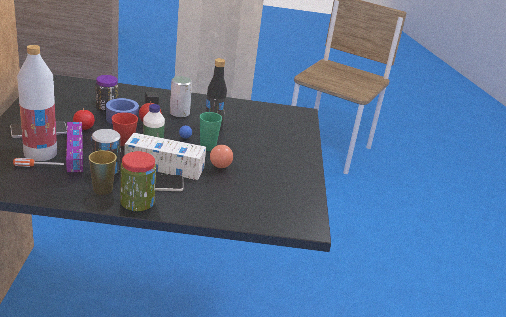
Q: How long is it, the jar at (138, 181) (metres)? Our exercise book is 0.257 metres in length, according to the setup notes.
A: Around 0.15 m, longest side.
